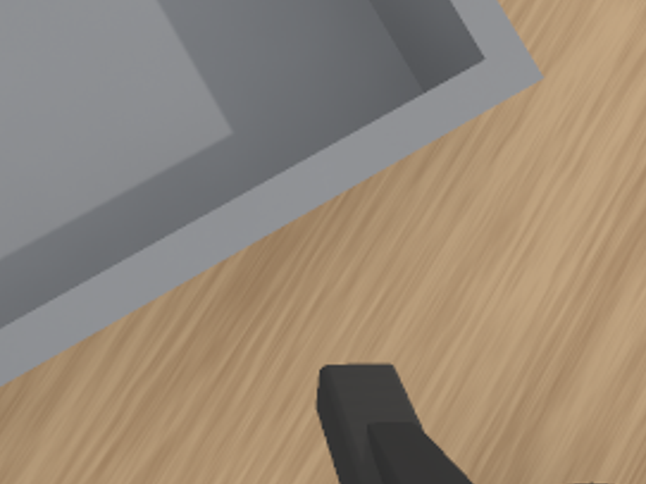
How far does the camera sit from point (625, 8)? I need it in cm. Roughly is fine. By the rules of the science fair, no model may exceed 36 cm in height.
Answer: 21 cm
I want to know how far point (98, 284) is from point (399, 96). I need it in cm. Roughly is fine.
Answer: 8 cm
